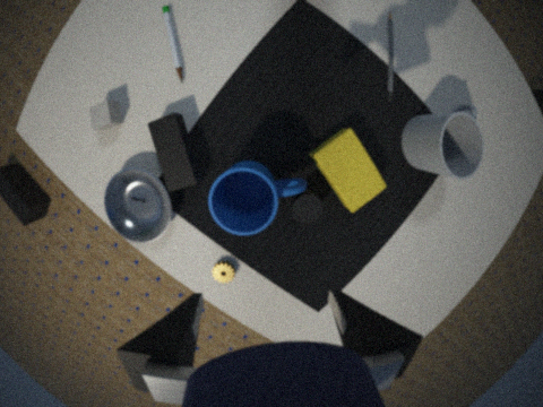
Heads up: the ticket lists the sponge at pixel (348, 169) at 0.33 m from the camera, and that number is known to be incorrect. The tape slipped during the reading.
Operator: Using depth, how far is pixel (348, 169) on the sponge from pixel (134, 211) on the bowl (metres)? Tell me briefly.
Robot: 0.307 m
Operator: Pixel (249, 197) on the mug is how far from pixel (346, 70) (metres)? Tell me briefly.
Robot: My estimate is 0.22 m.
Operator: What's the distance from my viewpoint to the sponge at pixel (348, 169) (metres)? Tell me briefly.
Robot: The depth is 0.297 m.
